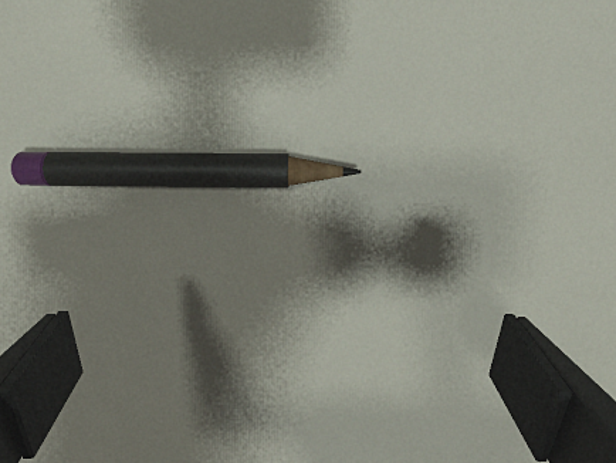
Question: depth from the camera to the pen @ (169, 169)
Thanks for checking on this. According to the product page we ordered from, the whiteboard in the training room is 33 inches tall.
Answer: About 5 inches

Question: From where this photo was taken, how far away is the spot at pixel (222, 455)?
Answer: About 7.2 inches

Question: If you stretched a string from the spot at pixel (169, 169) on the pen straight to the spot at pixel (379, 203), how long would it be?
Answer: About 2.7 inches

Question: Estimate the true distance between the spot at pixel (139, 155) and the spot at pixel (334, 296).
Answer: About 3.2 inches

